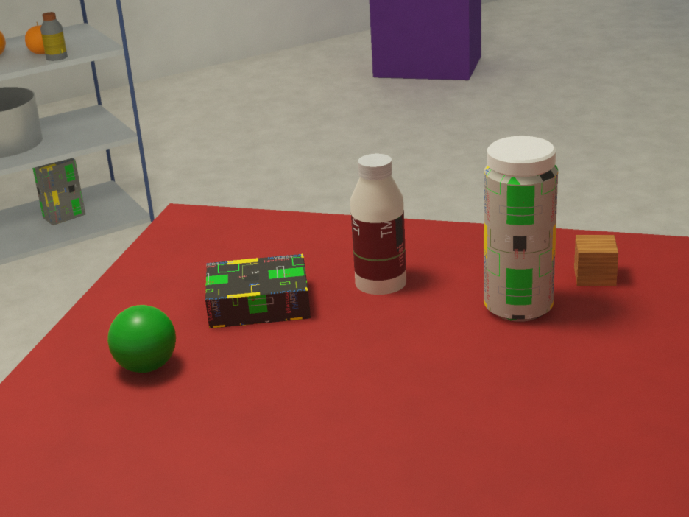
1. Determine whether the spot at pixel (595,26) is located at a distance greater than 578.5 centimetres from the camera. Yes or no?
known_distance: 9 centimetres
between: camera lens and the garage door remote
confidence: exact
No
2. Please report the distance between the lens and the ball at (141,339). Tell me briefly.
Along the camera's viewing axis, the ball at (141,339) is 89.3 centimetres out.
